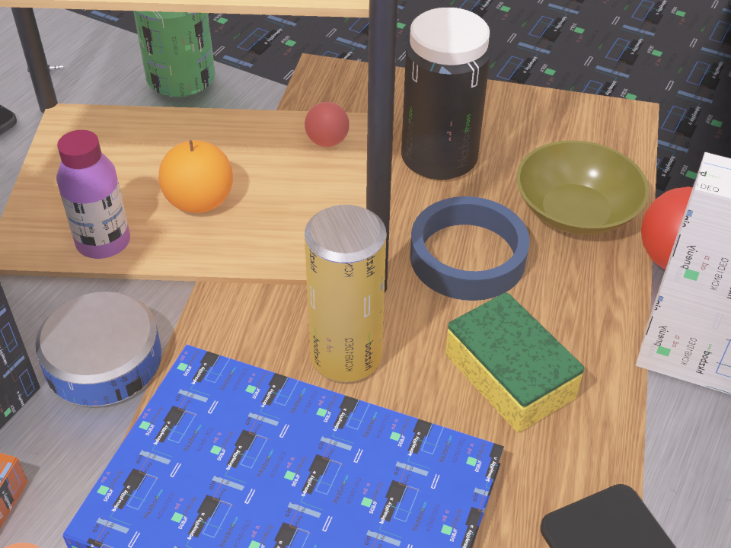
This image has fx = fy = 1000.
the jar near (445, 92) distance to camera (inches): 31.6
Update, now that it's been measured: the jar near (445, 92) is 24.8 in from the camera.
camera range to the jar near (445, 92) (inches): 24.8
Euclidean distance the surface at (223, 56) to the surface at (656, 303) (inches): 55.4
